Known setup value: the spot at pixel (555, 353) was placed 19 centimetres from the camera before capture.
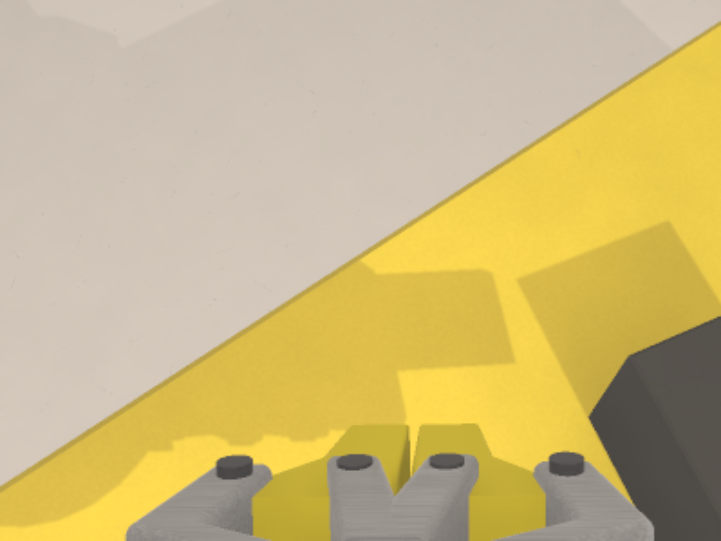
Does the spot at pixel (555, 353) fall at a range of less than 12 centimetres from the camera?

nope

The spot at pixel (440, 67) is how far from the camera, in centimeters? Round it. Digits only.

97

